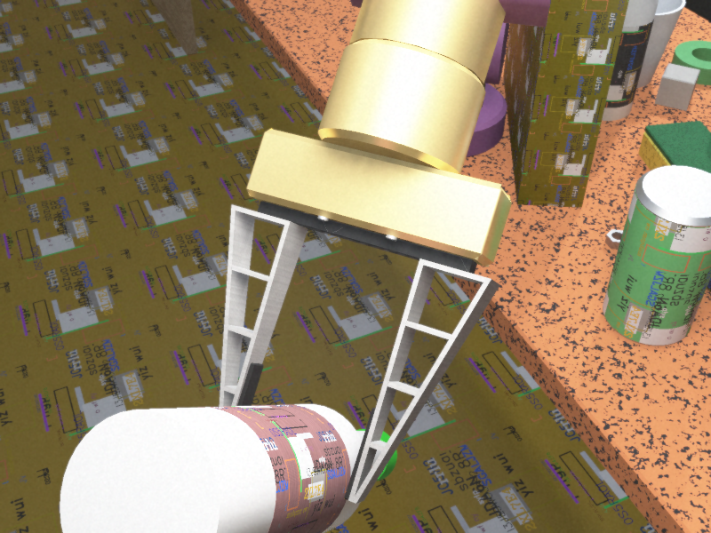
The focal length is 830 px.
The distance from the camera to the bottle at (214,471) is 10.1 inches.
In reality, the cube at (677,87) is 1.3 inches wide.
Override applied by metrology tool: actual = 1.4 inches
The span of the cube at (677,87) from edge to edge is 1.4 inches.
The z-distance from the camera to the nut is 29.3 inches.
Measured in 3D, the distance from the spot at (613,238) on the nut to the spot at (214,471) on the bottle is 21.8 inches.
